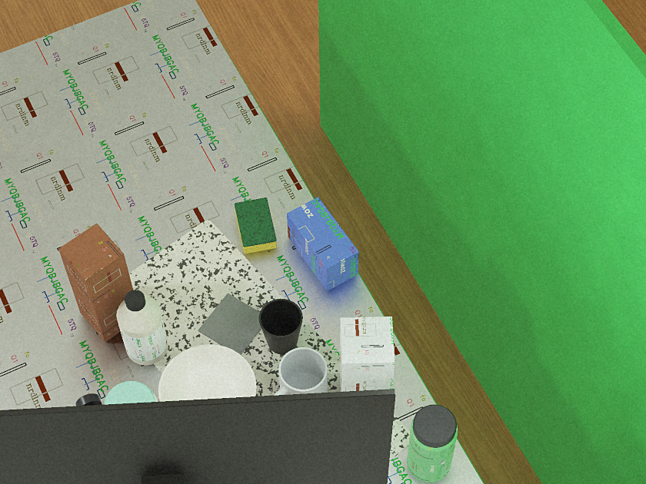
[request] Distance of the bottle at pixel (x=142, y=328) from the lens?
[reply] 2.04 m
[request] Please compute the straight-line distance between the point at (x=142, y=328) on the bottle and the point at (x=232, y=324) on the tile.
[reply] 0.18 m
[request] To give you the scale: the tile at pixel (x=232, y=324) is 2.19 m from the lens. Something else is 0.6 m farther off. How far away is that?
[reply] 2.79 m
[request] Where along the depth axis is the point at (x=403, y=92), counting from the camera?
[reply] 2.56 m
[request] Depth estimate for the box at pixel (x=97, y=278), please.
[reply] 2.02 m
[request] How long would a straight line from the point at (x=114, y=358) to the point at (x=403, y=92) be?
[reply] 0.78 m
